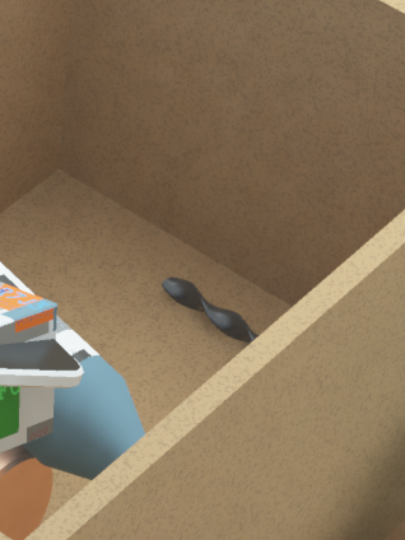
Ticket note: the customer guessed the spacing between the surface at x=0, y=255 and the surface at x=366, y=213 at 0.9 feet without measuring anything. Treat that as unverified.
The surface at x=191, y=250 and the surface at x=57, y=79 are 0.4 feet apart.
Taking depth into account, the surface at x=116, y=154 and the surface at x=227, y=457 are 1.3 feet apart.
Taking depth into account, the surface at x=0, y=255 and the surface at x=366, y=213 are 0.7 feet apart.
